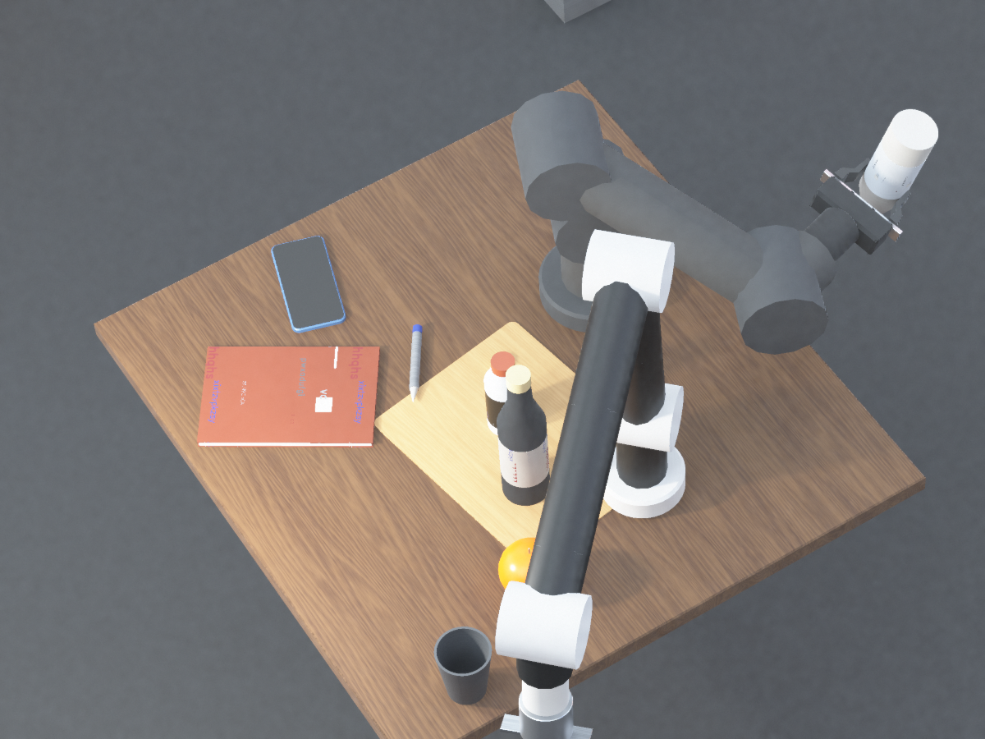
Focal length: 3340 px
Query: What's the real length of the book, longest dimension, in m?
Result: About 0.22 meters.
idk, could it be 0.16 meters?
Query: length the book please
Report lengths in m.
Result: About 0.22 meters.
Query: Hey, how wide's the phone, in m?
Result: About 0.07 meters.
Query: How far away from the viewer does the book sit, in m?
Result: About 4.23 meters.
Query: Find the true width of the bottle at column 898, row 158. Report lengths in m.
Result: About 0.06 meters.
